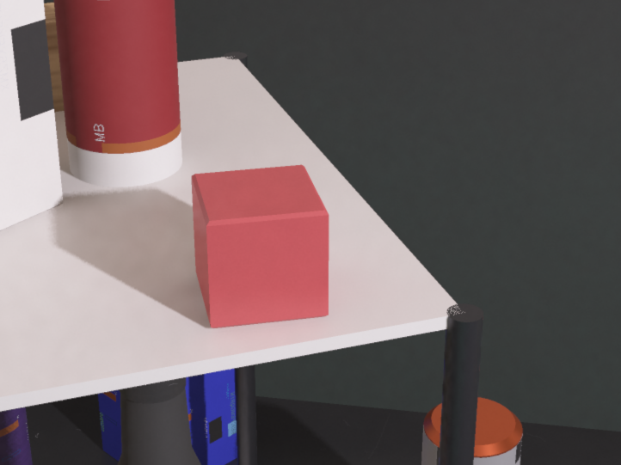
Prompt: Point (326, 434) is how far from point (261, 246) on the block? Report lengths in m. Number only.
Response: 0.507

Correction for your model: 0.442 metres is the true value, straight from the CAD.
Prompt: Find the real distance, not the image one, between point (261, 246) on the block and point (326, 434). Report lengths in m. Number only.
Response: 0.442

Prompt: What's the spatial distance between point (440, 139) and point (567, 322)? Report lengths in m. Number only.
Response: 0.195

